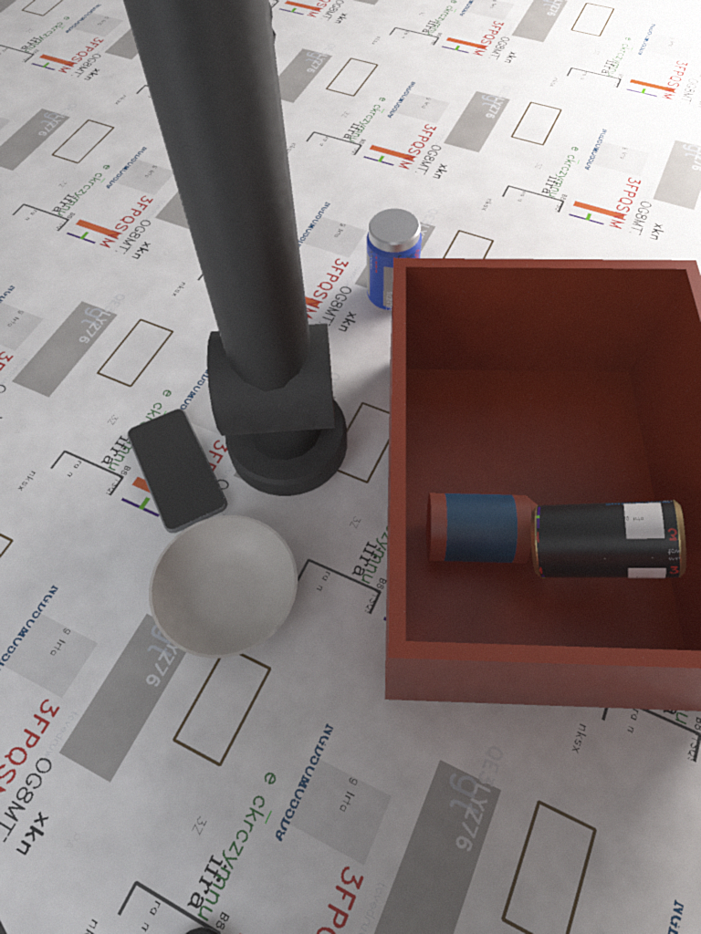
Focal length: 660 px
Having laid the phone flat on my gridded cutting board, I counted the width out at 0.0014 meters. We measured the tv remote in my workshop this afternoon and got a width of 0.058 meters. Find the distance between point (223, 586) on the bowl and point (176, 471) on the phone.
0.149 meters
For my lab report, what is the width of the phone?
0.0014 meters can't be right. It looks like about 0.07 meters.
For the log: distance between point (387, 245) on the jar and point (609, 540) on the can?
0.417 meters
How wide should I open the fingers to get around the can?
0.063 meters
